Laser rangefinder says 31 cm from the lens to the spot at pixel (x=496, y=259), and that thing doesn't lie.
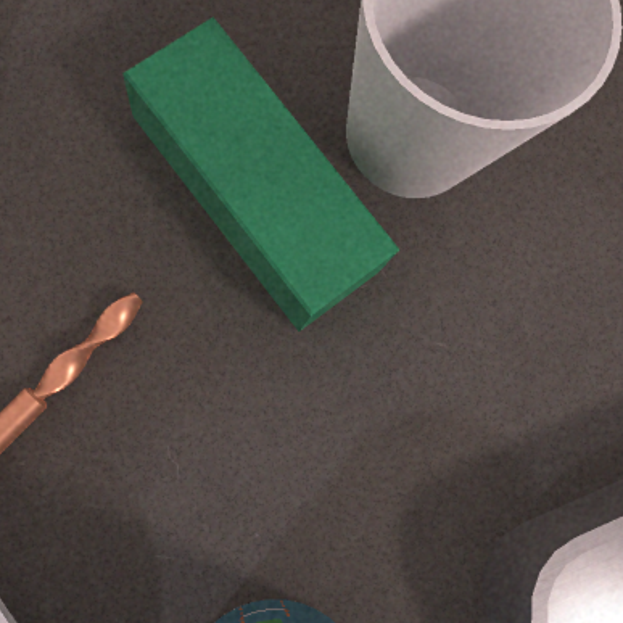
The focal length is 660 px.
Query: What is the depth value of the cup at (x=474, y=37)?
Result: 29 cm.
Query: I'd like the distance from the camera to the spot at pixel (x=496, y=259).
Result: 31 cm.
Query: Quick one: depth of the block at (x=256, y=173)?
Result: 26.1 cm.
